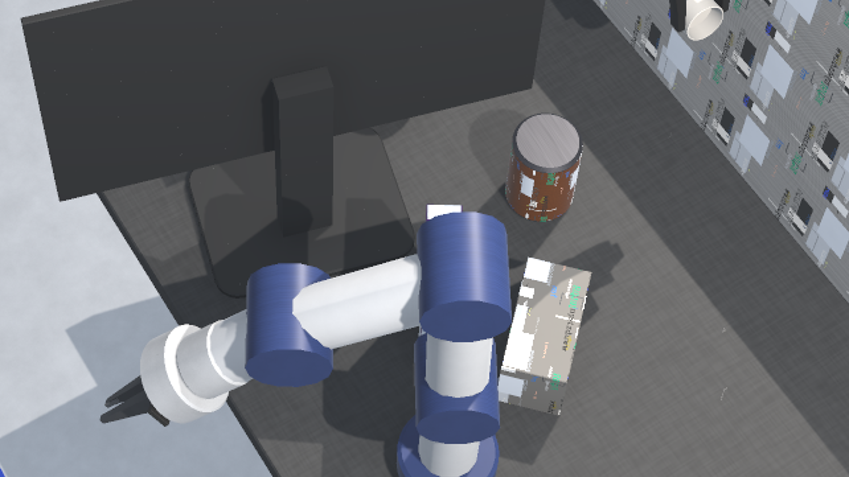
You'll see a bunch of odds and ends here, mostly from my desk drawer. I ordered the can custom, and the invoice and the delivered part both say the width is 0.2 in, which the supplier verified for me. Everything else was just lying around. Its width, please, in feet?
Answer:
I think there's been a mix-up: it looks like 0.2 ft, not 0.2 in.
